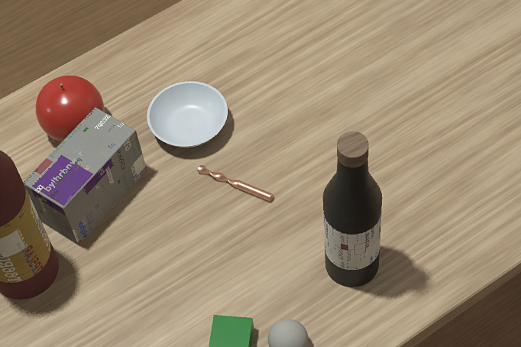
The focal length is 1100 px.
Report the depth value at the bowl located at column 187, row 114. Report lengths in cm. 134 centimeters
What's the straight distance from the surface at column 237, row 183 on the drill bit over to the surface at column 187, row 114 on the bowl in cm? 12.4 centimeters
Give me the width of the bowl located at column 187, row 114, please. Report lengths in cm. 9.6 centimeters
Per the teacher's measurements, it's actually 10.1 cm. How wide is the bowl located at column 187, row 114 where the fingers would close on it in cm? 10.1 centimeters
